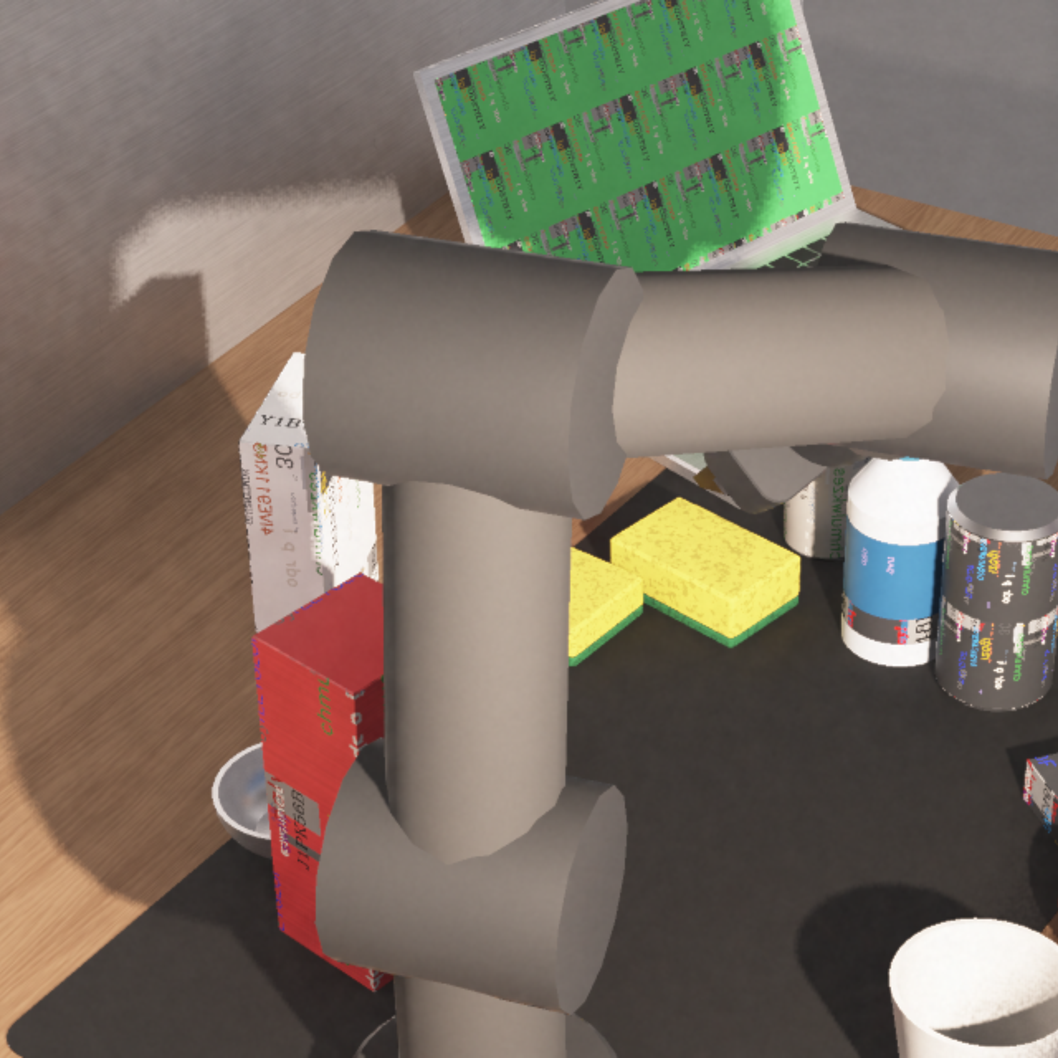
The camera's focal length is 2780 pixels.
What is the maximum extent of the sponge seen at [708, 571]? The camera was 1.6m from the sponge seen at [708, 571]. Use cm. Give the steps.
Depth = 160.0 cm (given)
Edge pixels: (624, 531), (783, 611)
Span in pixels = √((783 - 624)² + (611 - 531)²) = 178 px
Physical span = depth · span in pixels / focal length = 160.0 · 178 / 2780 = 10.2 cm
